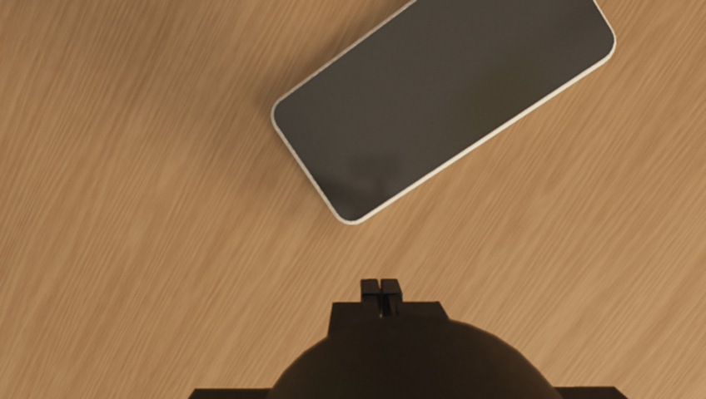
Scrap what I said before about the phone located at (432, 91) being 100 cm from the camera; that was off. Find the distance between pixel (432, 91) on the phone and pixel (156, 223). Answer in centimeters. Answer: 17
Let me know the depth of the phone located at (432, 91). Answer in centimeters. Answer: 14.9
